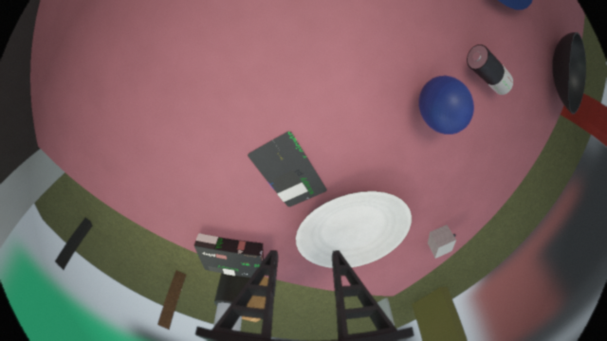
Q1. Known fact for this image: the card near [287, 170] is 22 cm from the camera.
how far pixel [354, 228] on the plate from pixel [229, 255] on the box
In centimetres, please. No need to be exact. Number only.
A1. 19

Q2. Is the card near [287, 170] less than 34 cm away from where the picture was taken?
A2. Yes.

